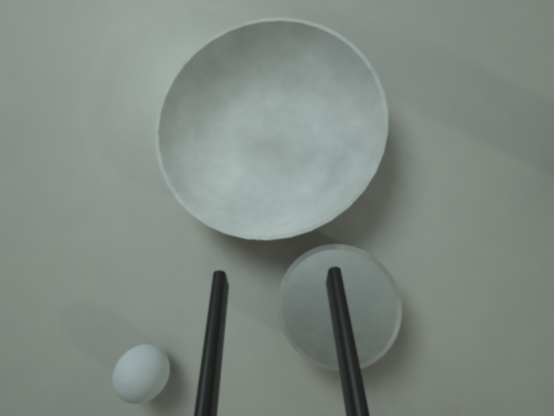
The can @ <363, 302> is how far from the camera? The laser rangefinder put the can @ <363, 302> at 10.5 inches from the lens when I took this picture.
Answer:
10.5 inches.
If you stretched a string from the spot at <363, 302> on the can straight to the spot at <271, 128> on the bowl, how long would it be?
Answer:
8.2 inches.
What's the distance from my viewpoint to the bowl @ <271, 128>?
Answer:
13.7 inches.
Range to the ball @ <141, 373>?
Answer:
11 inches.
